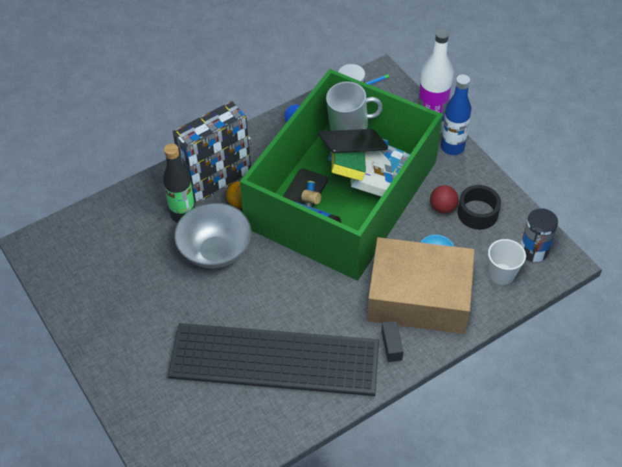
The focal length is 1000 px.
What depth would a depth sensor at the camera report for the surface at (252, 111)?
3.8 m.
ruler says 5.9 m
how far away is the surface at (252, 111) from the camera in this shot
5.9 m.
